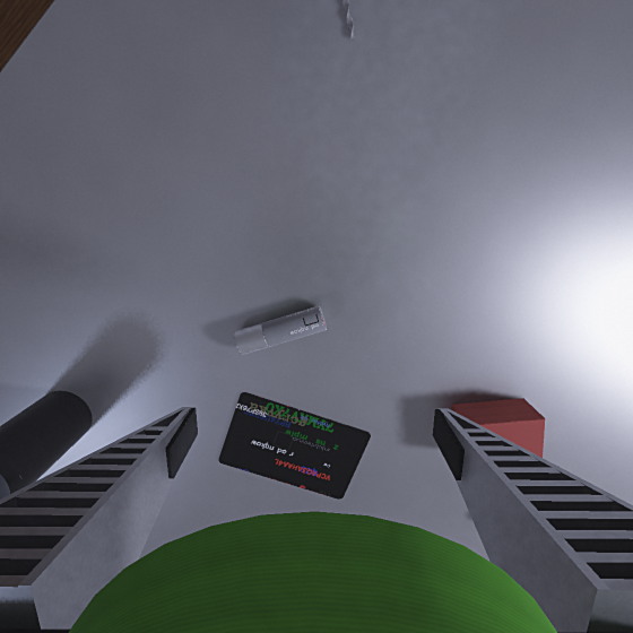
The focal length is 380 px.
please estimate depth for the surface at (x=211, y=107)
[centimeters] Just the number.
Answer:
19
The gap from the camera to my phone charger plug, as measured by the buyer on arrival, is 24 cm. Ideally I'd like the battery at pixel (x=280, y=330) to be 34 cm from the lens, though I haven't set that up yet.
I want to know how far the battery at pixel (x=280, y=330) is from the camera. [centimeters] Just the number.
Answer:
21
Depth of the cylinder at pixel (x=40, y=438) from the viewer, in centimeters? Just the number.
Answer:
20
